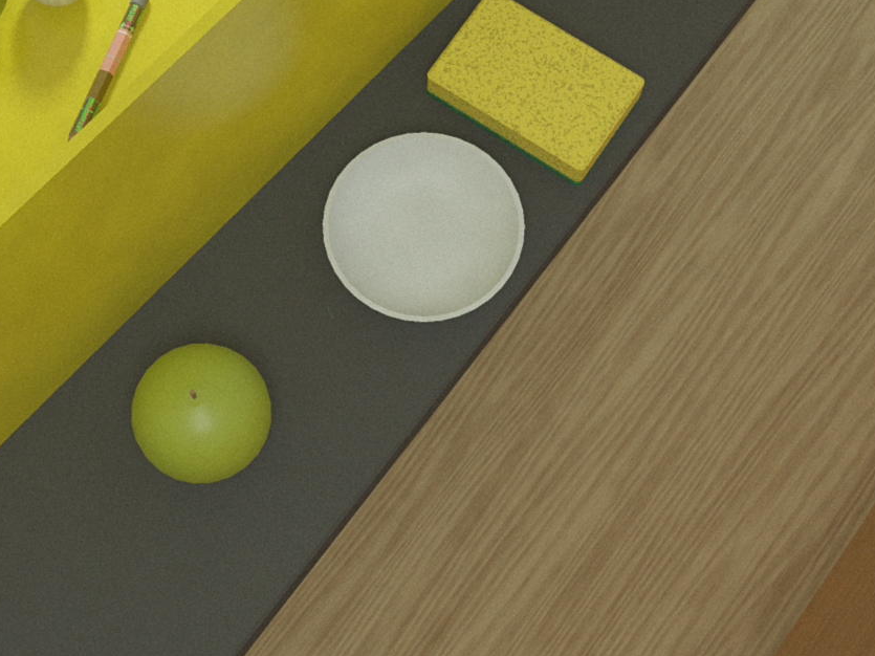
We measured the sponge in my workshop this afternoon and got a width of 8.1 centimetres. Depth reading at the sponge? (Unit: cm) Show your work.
Real span ~ 8.1 cm (given)
Endpoints: (500, 140), (566, 32)
Span in pixels = sqrt((566 - 500)**2 + (140 - 32)**2) = 127 px
Focal length ~ 1710 px
Distance = focal length * real span / span in pixels = 1710 * 8.1 / 127 = 109.1 cm
